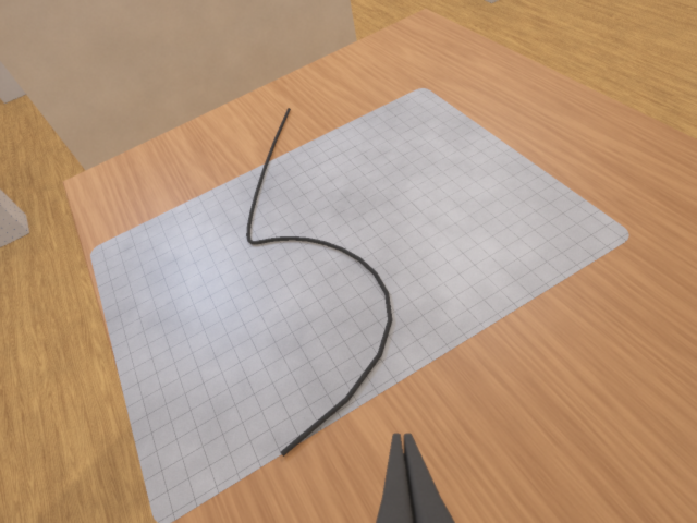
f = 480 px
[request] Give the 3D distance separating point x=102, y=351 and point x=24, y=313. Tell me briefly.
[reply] Roughly 348 mm.
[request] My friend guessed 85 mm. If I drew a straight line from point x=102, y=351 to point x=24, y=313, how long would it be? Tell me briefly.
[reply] 348 mm
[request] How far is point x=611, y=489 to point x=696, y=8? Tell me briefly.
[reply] Just about 2219 mm.
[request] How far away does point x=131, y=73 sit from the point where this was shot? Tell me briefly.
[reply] I'd say 747 mm.
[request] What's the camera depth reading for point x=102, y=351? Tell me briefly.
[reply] It's about 1304 mm away.
